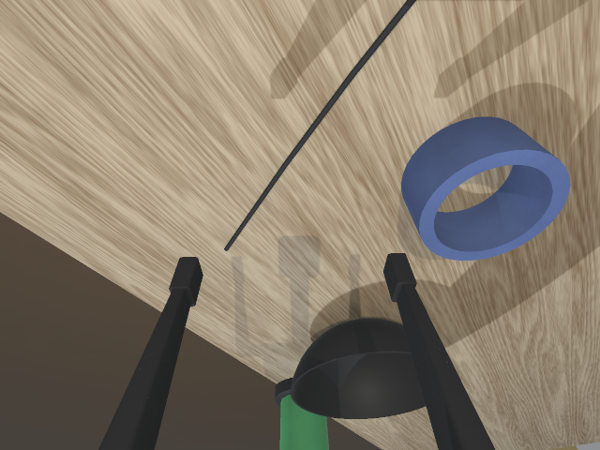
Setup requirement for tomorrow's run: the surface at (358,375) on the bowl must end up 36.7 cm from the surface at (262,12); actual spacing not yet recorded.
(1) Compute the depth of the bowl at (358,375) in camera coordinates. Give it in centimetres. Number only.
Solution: 44.3
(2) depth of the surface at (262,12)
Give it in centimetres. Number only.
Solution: 17.9
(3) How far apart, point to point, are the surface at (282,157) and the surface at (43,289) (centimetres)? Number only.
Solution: 168.5
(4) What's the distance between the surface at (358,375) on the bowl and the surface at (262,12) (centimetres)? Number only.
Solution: 43.4
